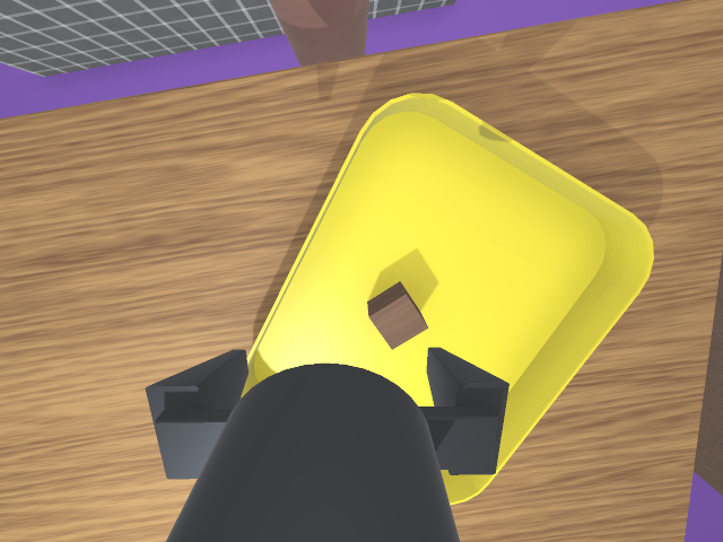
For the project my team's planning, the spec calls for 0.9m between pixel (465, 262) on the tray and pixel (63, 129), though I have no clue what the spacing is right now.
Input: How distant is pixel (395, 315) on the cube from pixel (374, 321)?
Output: Just about 0.02m.
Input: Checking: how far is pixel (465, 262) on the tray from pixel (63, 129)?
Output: Estimated: 0.34m.
